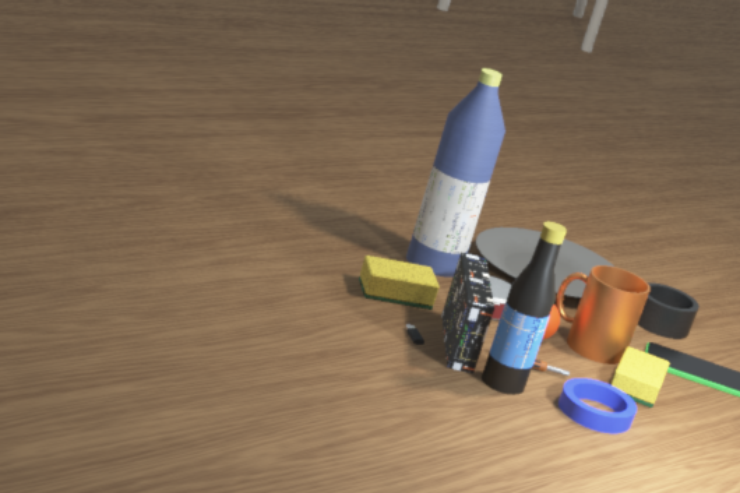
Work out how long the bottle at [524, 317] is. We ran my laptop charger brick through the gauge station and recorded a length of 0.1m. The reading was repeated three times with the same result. 0.24m
